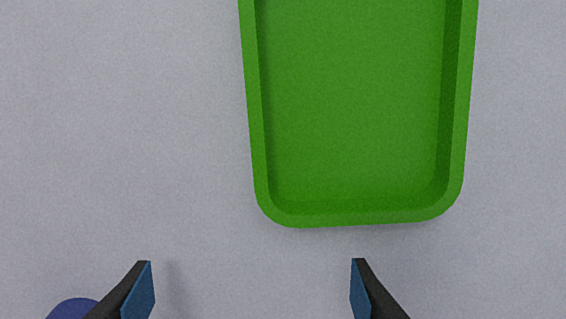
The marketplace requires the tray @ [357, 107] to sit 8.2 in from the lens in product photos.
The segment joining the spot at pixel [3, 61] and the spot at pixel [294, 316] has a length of 7.3 in.
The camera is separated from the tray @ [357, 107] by 6.8 in.
